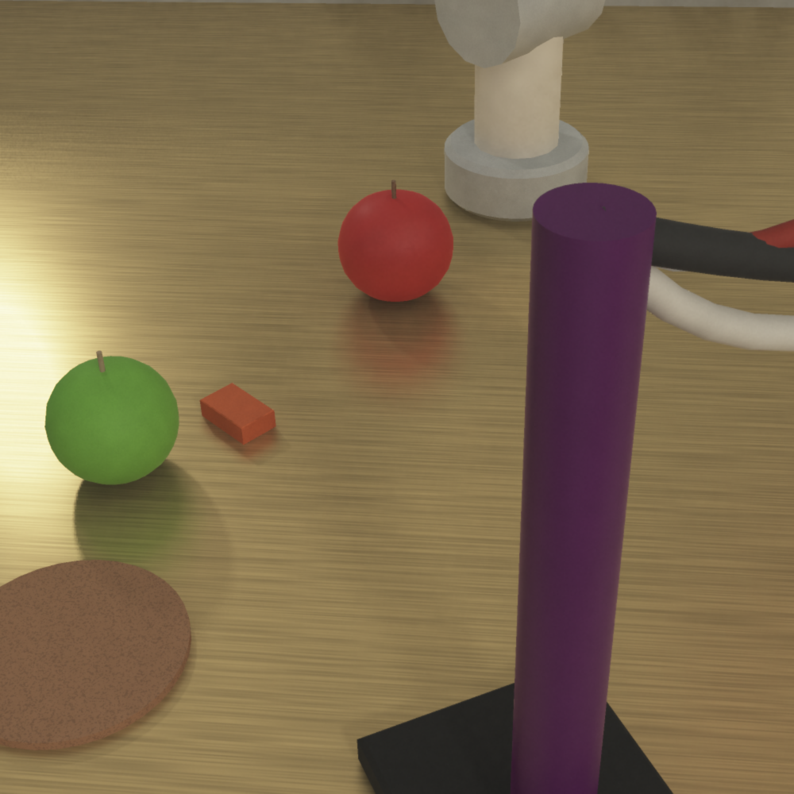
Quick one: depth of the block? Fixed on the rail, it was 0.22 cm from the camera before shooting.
It looks closer to 62.5 cm, so I'd double-check that 0.22 cm.

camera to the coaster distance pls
51.2 cm

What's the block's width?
2.3 cm

